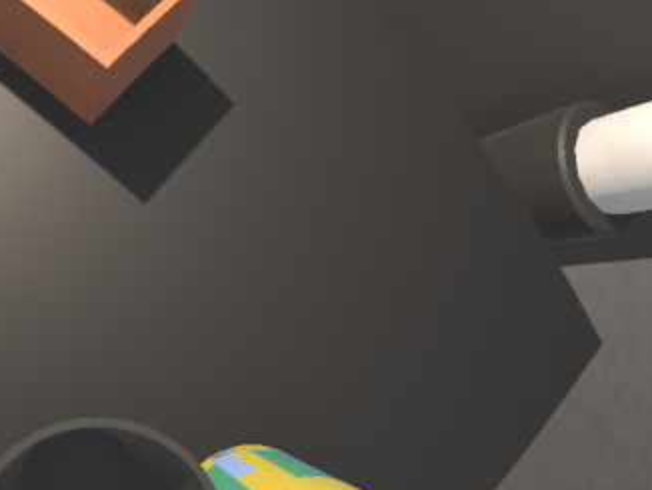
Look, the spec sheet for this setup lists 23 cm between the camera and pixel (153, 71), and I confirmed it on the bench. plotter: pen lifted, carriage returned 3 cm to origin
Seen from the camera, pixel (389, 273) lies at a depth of 26 cm.
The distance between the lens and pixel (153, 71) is 23 cm.
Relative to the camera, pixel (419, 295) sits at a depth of 27 cm.
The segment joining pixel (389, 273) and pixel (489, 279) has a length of 5 cm.
